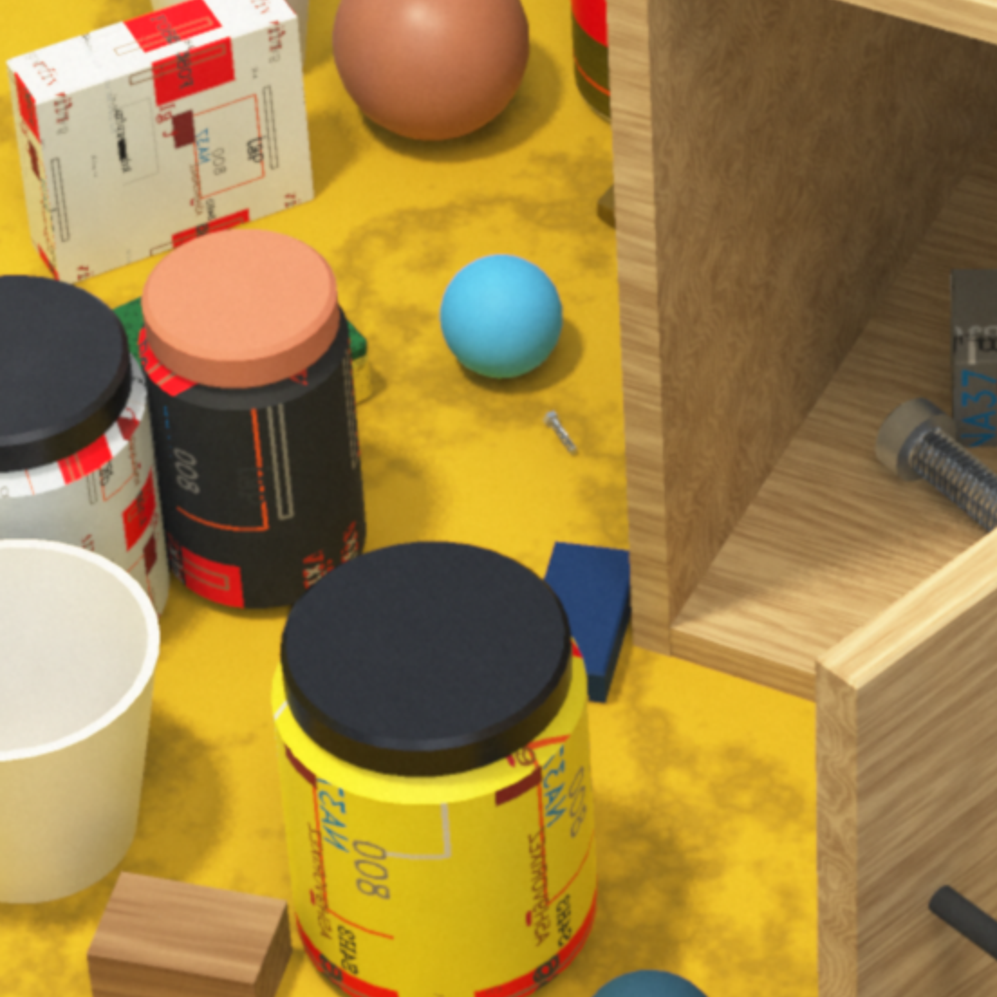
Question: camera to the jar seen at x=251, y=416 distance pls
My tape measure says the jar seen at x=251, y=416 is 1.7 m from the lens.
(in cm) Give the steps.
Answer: Distance from the camera = 170.0 cm (as stated)
There's nothing to calculate: the depth is 170.0 cm.
